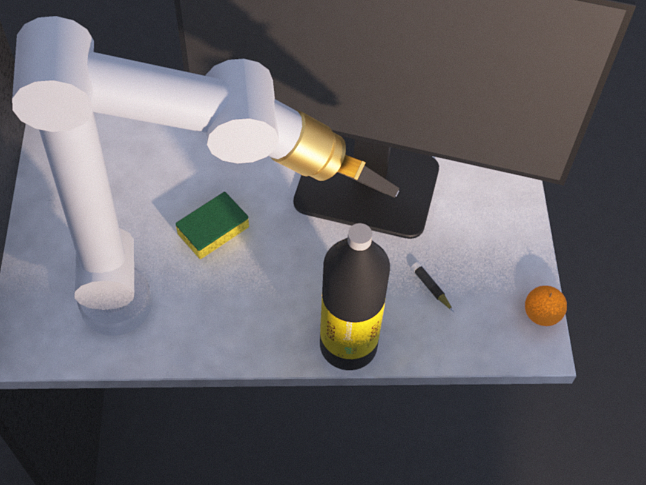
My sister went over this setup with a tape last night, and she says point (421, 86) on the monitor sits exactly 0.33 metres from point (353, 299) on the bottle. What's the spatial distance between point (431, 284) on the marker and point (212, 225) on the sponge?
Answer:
0.35 metres
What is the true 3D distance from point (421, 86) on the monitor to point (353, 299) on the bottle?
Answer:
It comes to 0.33 metres.
